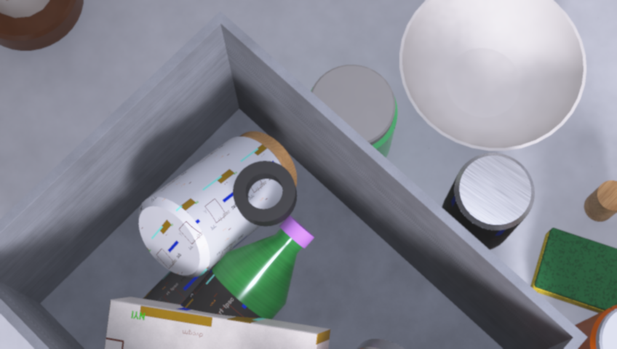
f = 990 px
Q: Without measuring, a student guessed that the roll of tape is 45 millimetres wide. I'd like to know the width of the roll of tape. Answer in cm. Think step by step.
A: Depth: about 85.1 cm
Endpoints: (233, 193), (296, 193)
Size in pixels = 296 - 233 = 63 px
Actual size = depth * size in pixels / focal length = 85.1 * 63 / 990 = 5.4 cm
